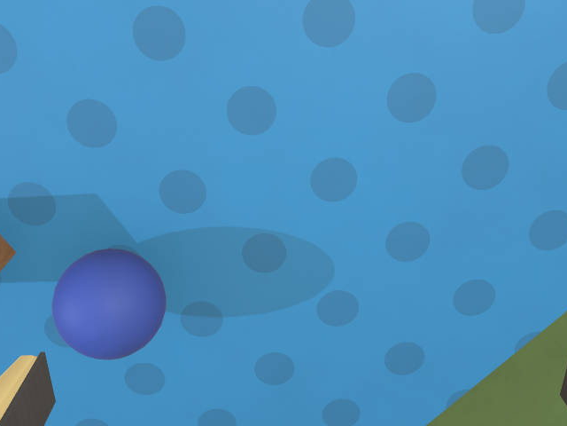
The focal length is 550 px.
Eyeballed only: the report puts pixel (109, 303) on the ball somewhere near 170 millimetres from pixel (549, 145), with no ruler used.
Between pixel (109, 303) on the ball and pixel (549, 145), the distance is 166 millimetres.
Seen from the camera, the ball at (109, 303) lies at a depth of 180 millimetres.
